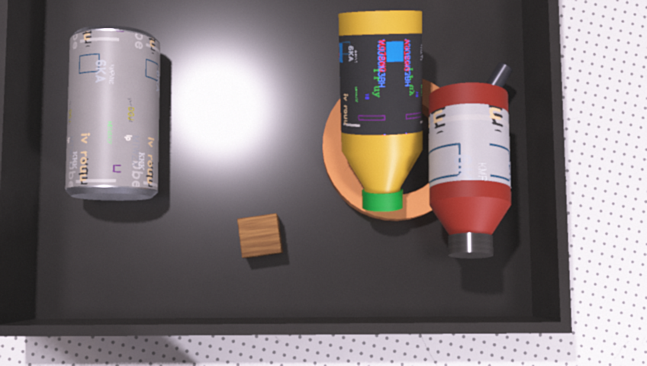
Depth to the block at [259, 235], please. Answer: The depth at the block at [259, 235] is 58.1 cm.
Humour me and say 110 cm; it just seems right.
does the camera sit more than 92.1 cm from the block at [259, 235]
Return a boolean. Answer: false
